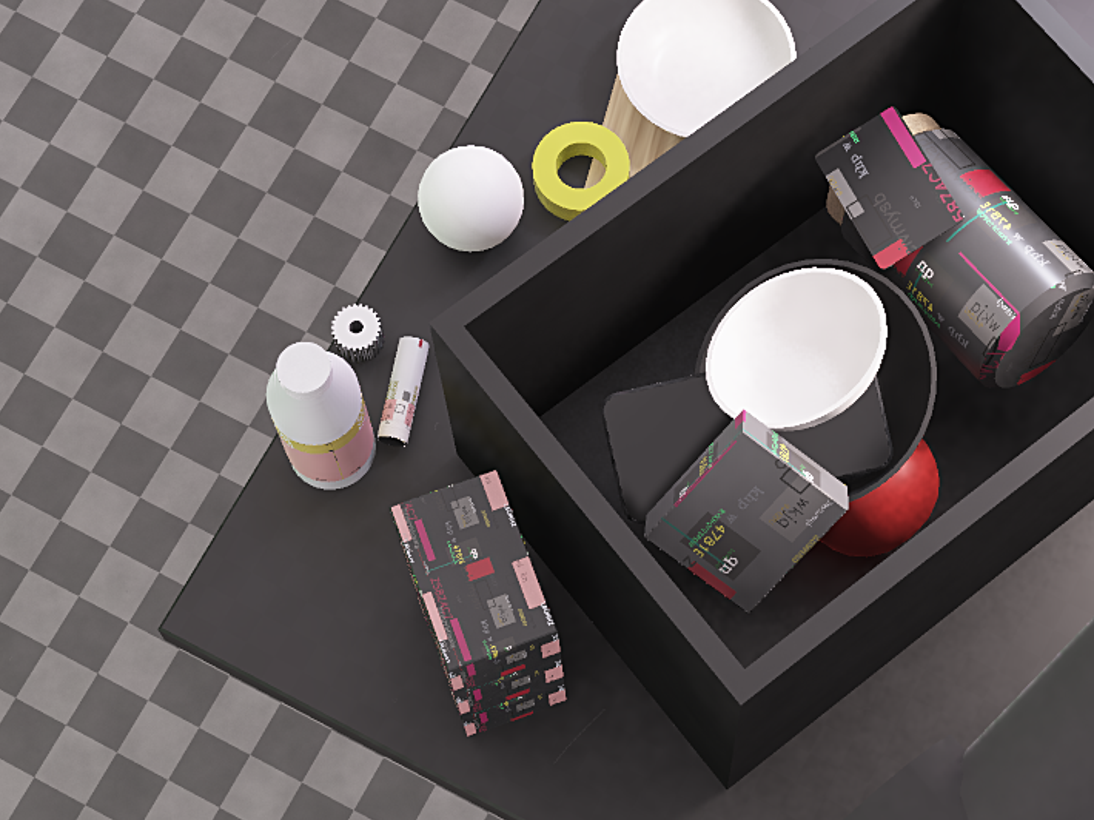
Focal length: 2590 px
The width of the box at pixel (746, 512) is 0.09 metres.
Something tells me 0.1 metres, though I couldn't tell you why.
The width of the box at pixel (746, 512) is 0.09 metres.
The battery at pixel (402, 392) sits 1.56 metres from the camera.
